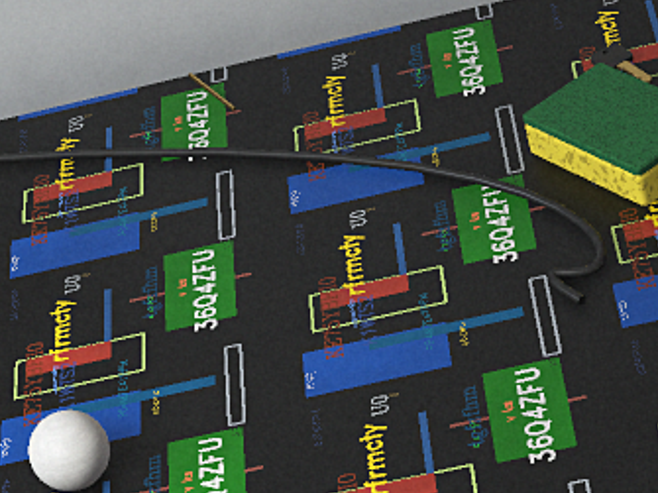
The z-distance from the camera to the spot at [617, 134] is 1.59 m.
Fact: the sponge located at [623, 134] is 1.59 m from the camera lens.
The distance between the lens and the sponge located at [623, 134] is 1.59 m.
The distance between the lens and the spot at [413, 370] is 1.51 m.
